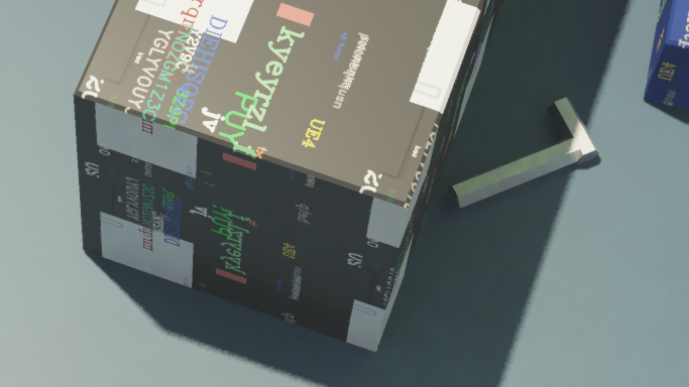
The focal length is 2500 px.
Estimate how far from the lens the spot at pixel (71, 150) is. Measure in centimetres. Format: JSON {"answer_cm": 56.8}
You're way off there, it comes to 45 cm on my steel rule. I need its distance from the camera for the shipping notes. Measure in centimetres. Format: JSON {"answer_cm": 45}
